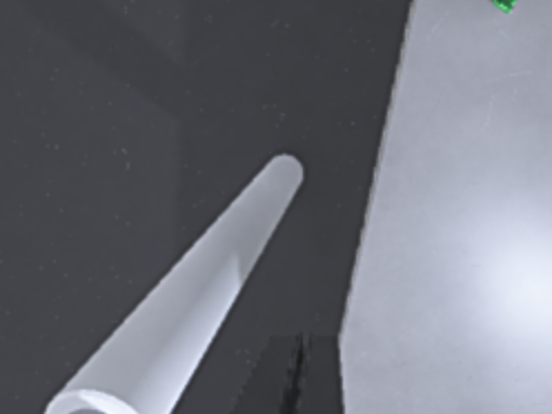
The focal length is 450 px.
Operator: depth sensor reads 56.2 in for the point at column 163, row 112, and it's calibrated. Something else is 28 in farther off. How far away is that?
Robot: It works out to 84.2 in.
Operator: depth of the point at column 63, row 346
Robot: It's 73 in away.
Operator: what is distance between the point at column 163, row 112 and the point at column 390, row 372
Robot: 46.6 in
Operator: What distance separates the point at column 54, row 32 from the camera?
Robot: The camera is 55.8 in from the point at column 54, row 32.
